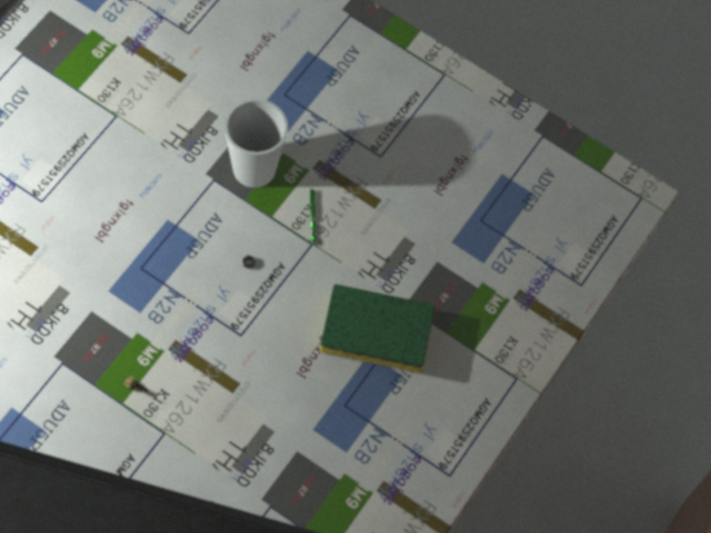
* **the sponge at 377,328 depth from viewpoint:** 1.88 m
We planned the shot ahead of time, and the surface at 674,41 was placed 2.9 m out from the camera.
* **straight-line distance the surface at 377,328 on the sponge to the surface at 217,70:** 0.35 m
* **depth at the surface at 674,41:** 2.9 m
